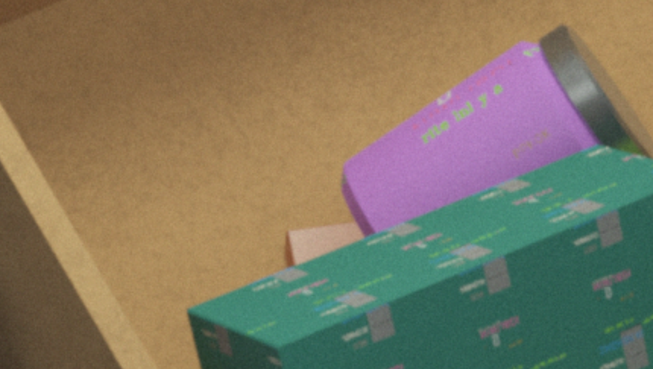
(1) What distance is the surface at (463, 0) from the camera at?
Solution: 1.78m
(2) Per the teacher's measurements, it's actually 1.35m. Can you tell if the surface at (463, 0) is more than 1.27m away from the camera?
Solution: yes
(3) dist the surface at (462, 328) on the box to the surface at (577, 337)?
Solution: 0.04m
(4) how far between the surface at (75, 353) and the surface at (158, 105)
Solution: 0.21m
